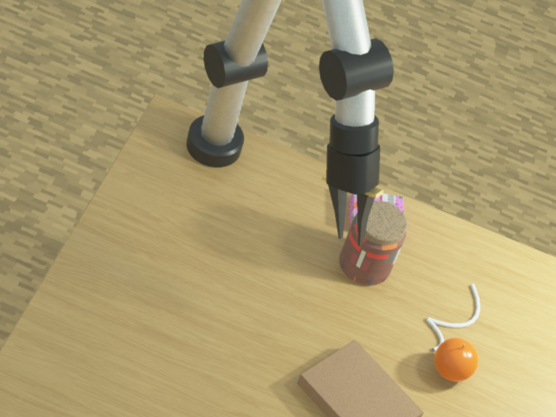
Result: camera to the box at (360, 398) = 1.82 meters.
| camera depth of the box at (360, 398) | 1.82 meters |
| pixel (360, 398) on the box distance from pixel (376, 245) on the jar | 0.19 meters |
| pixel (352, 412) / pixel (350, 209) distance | 0.32 meters |
